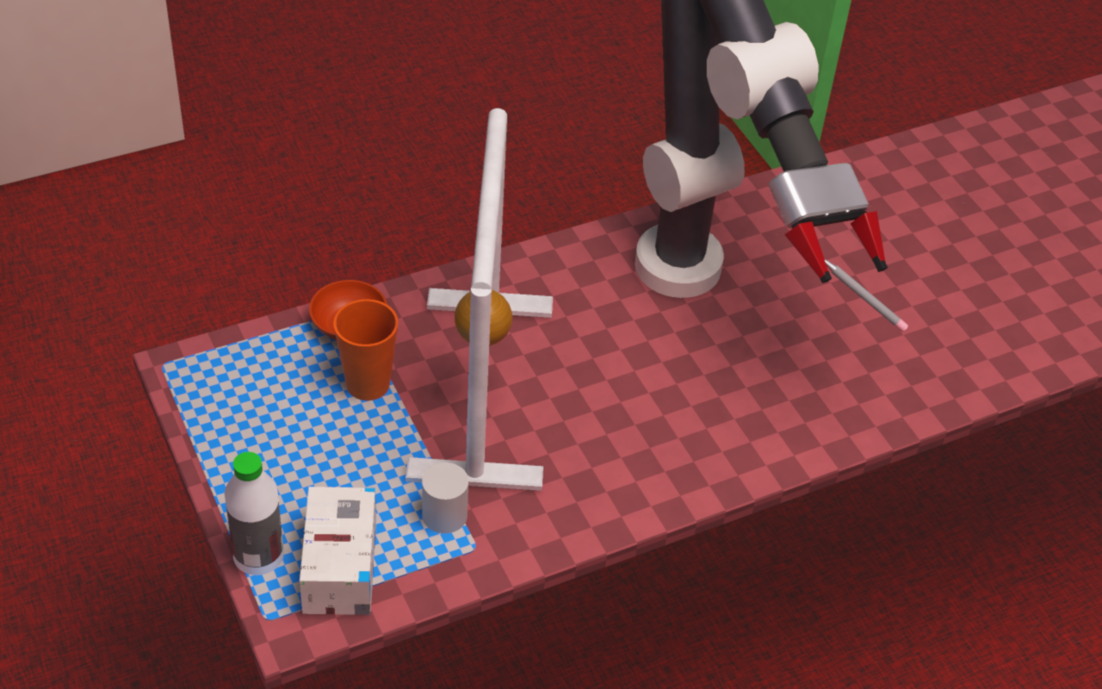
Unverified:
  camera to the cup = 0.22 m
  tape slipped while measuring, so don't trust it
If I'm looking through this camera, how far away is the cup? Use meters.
2 m
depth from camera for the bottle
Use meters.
1.83 m
